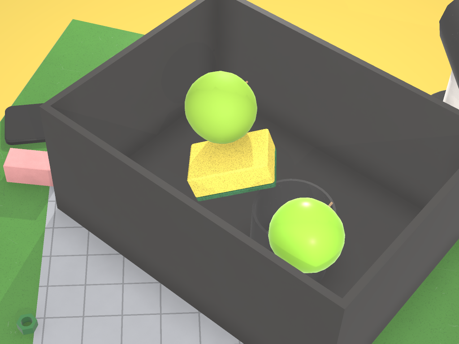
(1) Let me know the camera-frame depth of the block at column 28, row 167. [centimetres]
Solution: Estimated at 106 cm.
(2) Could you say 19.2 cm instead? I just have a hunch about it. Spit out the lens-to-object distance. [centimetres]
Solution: About 106 cm from the camera.
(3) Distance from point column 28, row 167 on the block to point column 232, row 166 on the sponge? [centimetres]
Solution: It comes to 27.6 cm.
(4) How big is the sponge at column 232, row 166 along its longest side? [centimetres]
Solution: 10.2 cm.
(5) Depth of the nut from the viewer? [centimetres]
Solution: Estimated at 94.2 cm.
